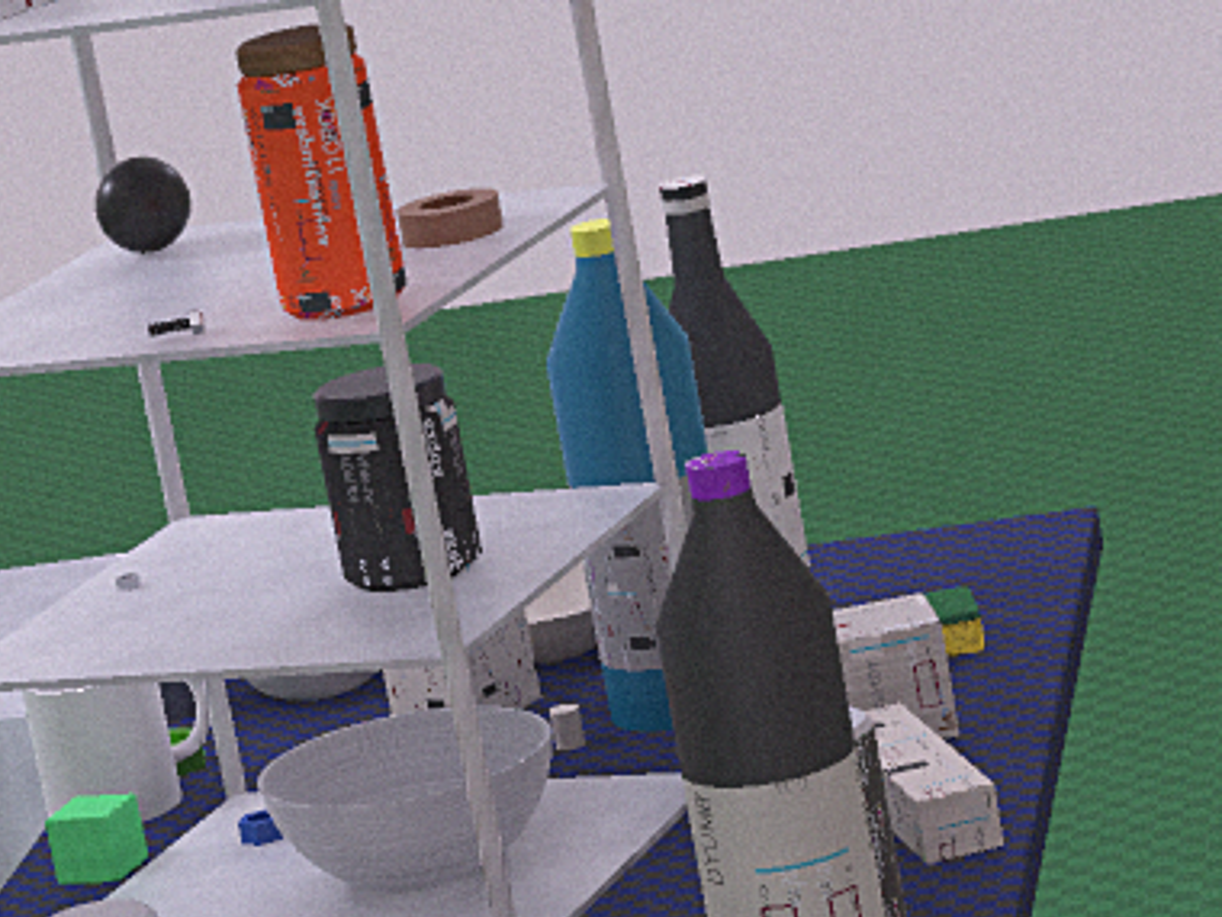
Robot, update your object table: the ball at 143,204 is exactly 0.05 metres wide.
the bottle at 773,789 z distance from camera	2.47 metres
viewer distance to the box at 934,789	2.77 metres
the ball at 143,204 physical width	0.05 metres
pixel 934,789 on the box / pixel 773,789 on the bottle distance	0.32 metres
